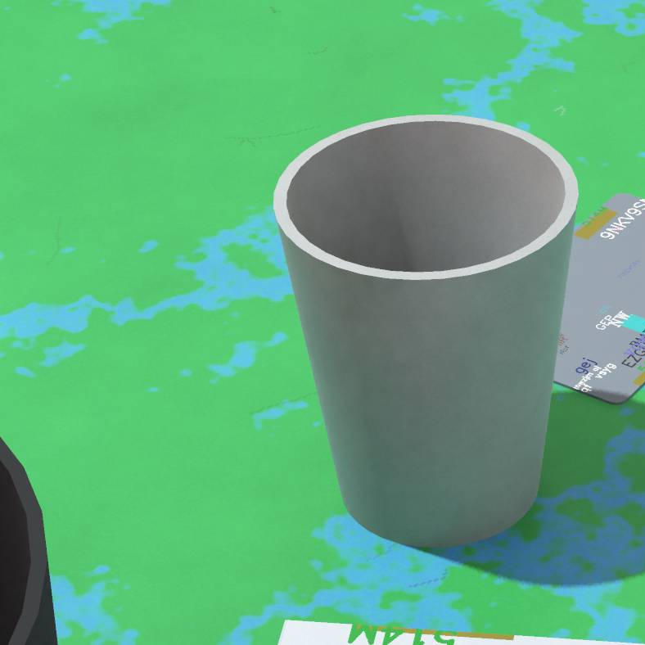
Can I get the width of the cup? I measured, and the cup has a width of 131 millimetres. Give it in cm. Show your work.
Actual size ≈ 13.1 cm, as given
Answer: 13.1 cm
